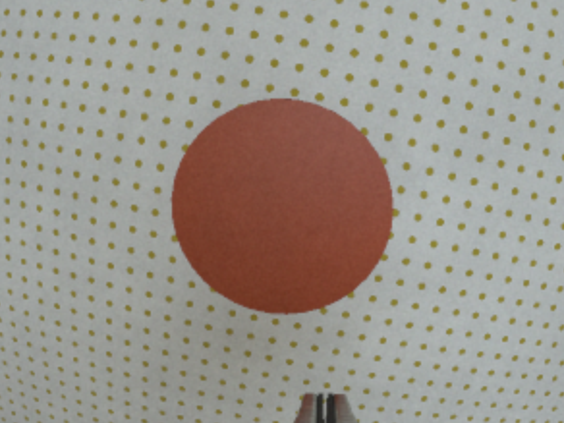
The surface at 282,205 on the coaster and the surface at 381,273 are 0.05 m apart.
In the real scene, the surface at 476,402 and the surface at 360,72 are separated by 0.164 m, point to point.
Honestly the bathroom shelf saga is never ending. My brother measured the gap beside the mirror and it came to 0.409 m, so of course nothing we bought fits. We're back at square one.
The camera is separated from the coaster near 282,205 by 0.179 m.
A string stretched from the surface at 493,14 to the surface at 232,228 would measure 0.133 m.
